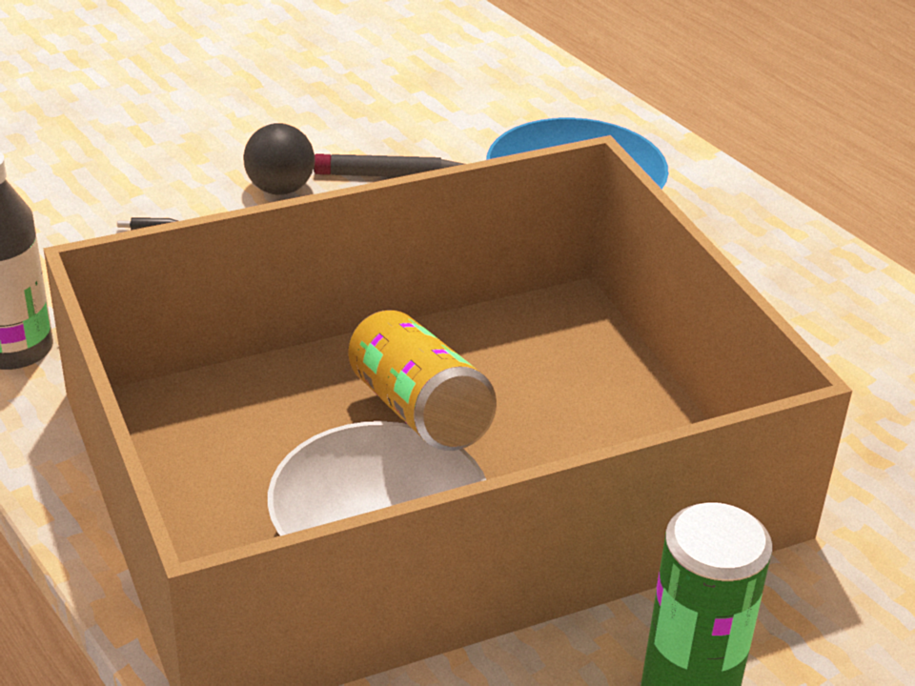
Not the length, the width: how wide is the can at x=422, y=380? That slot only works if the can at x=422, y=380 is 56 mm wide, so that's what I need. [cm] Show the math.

Depth ~ 95.5 cm
Edges: (393, 409), (450, 349)
Size in pixels = sqrt((450 - 393)**2 + (409 - 349)**2) = 83 px
Focal length ~ 1560 px
Actual size = depth * size in pixels / focal length = 95.5 * 83 / 1560 = 5.1 cm
